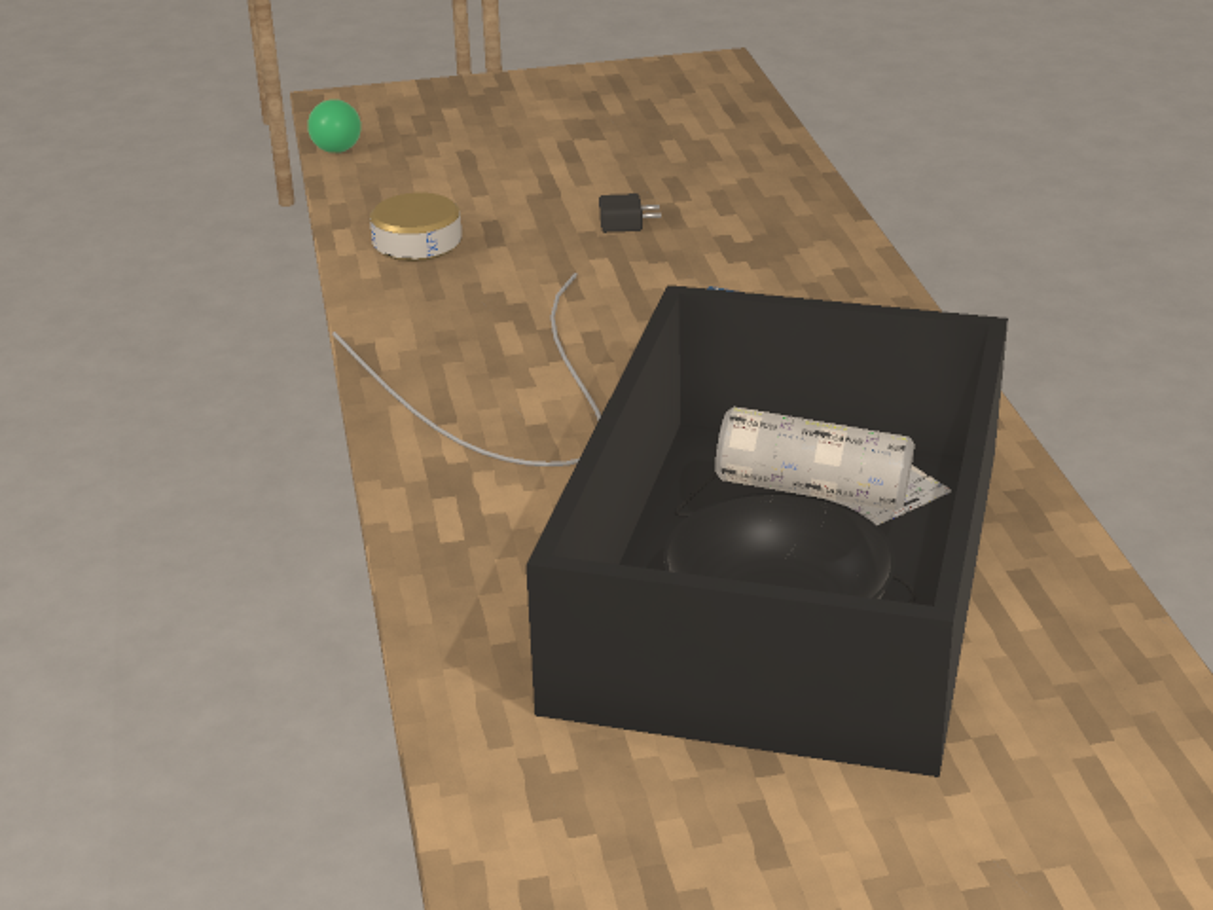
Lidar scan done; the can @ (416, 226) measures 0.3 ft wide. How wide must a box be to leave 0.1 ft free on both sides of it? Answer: 0.5 ft
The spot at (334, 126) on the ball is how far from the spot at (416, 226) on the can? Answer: approx. 1 ft
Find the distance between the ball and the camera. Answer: approx. 7.3 ft
